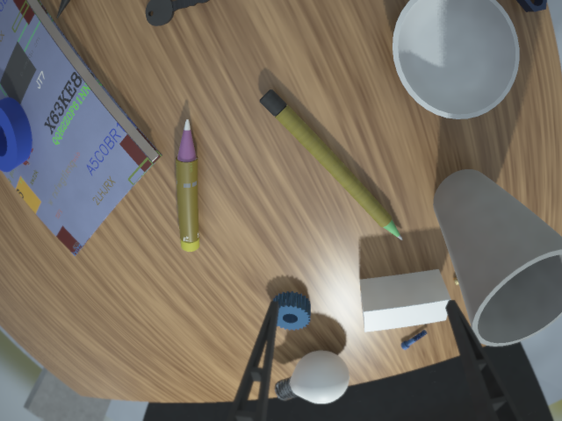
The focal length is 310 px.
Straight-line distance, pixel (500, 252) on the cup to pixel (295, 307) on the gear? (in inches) 7 inches.
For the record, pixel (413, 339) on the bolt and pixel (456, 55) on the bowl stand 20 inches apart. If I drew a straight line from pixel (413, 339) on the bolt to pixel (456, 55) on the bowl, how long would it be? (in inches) 20 inches.
